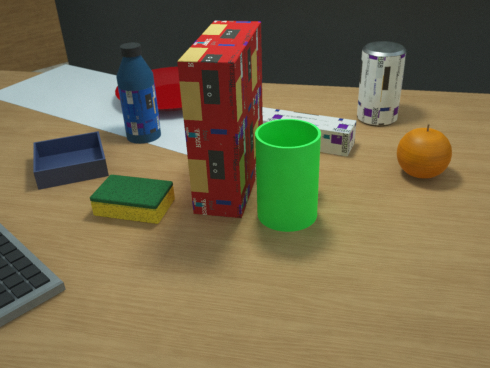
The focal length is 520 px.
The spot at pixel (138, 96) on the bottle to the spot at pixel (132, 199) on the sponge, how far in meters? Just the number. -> 0.21
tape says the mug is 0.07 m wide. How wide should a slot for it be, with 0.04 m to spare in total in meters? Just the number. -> 0.11
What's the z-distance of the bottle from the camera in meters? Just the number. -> 0.77
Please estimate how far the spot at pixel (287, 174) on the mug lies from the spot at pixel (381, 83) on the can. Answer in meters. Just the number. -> 0.31
